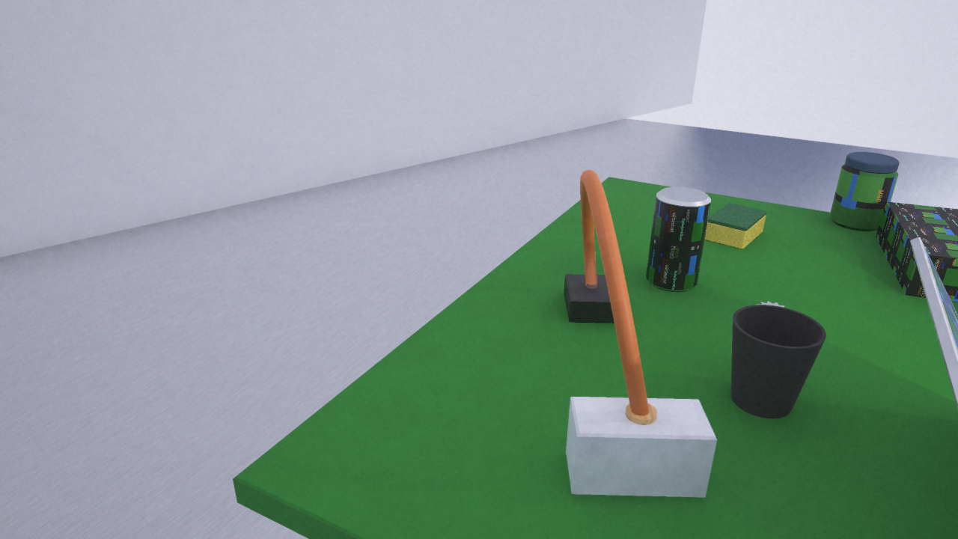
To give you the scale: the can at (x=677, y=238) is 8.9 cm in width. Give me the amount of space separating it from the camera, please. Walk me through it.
Physical size ≈ 8.9 cm (as stated)
Edges: (651, 235), (704, 243)
Size in the image = √((704 − 651)² + (243 − 235)²) = 54 px
Focal length ≈ 670 px
Distance = focal length × physical size ÷ size in the image = 670 × 8.9 ÷ 54 = 110.4 cm
